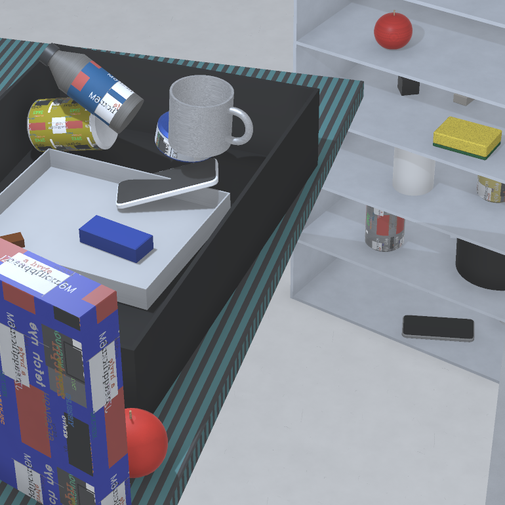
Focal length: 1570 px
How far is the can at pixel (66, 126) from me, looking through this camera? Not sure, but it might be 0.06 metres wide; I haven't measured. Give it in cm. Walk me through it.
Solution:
Actual size ≈ 7.1 cm
Endpoints: (71, 98), (73, 150)
Size in pixels = √((73 - 71)² + (150 - 98)²) = 52 px
Distance from the camera = focal length · actual size / size in pixels = 1570 · 7.1 / 52 = 214.4 cm
